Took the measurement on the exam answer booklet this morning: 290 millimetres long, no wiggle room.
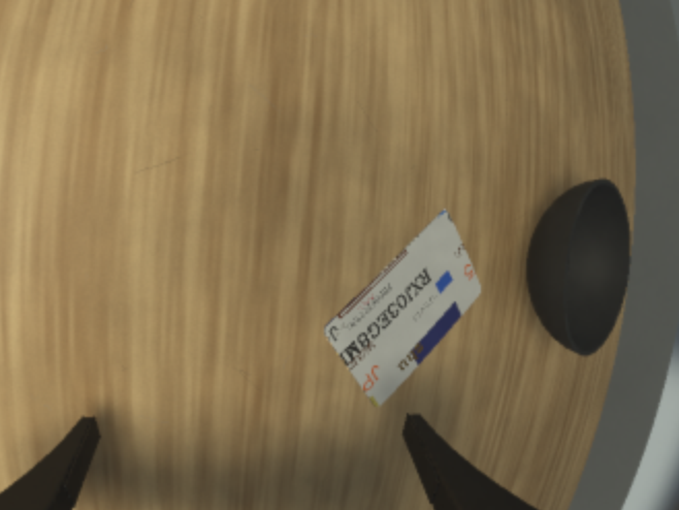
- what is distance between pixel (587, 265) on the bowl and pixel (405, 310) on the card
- Approximately 162 millimetres
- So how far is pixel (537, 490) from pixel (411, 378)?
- Approximately 226 millimetres
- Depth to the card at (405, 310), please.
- Approximately 201 millimetres
